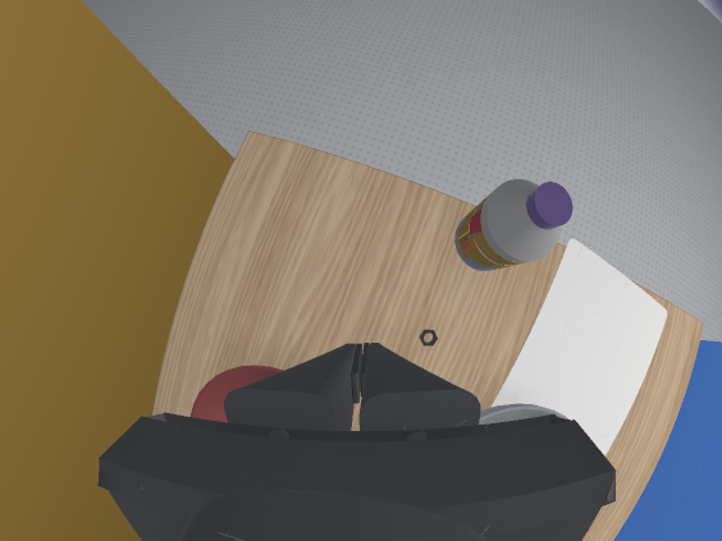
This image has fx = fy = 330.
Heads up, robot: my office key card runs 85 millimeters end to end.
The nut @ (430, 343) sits 320 millimeters from the camera.
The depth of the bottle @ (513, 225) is 213 millimeters.
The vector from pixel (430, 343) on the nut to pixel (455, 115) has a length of 1267 millimeters.
